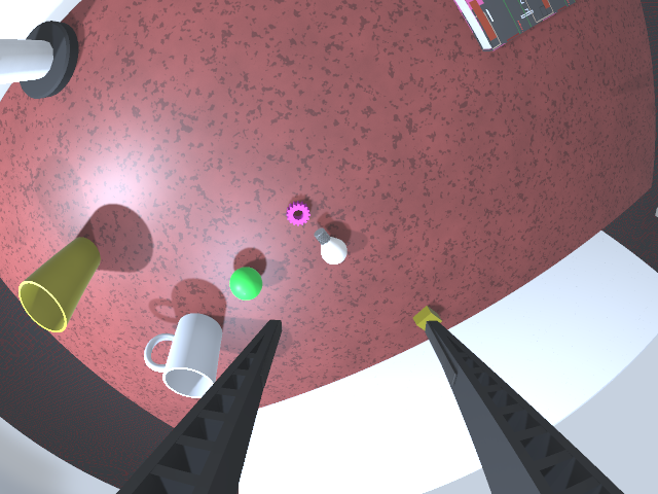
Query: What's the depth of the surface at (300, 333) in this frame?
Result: Roughly 17 inches.
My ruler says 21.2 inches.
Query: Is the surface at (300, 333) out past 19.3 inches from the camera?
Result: yes
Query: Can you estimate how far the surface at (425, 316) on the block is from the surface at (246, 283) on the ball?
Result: 13.1 inches
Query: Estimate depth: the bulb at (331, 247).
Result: That's 16.5 inches.
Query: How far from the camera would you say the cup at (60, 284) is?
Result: 11.1 inches.
